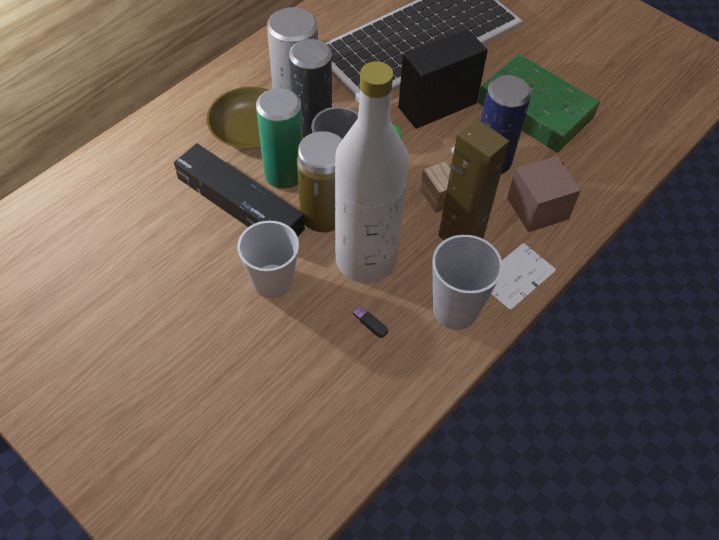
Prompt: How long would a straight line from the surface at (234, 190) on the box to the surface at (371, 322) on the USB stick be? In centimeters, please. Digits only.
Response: 24.3

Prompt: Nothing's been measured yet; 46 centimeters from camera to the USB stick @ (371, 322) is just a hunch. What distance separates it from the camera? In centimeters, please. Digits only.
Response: 91.7

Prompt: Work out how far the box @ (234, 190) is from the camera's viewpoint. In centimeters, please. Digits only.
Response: 98.5

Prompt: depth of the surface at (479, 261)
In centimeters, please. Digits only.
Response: 89.4

